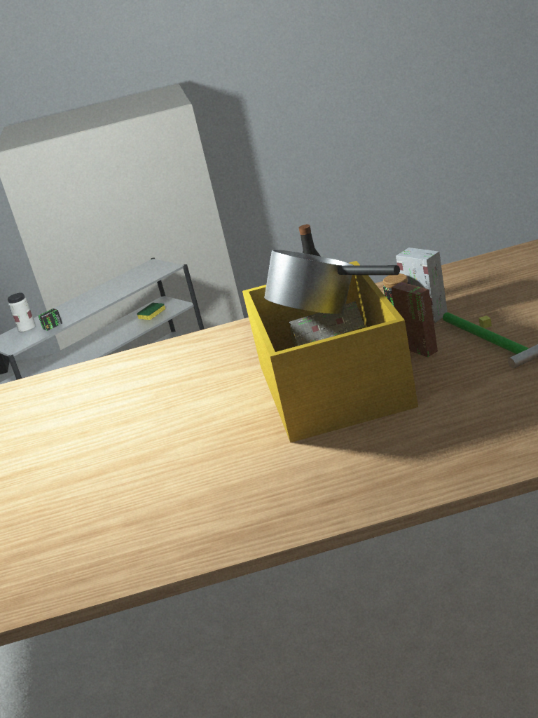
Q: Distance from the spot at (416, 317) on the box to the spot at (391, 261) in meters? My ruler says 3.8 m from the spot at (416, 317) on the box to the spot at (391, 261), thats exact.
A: 3.8 m
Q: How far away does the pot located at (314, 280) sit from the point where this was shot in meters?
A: 2.94 m
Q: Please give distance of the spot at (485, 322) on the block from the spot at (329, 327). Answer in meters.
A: 0.58 m
